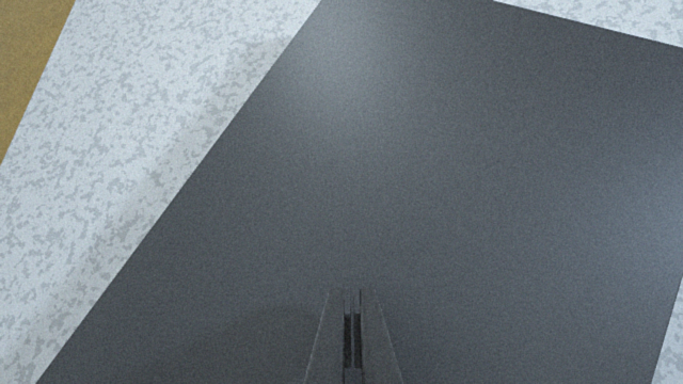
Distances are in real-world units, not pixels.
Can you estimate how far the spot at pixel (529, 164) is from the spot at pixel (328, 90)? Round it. 3 inches.
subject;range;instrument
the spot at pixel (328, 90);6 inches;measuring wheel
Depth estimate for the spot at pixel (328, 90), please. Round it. 6 inches.
